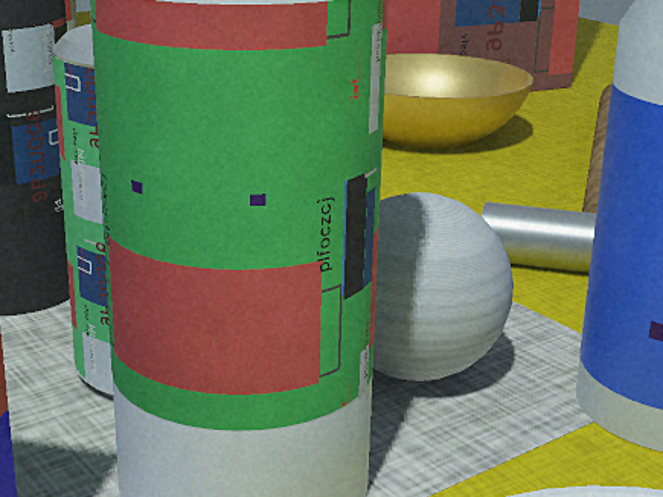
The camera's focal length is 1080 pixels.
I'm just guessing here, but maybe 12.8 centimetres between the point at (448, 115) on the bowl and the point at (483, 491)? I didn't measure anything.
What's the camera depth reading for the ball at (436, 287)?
35.2 centimetres, roughly.

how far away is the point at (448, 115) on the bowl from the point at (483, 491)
Straight line: 33 centimetres.

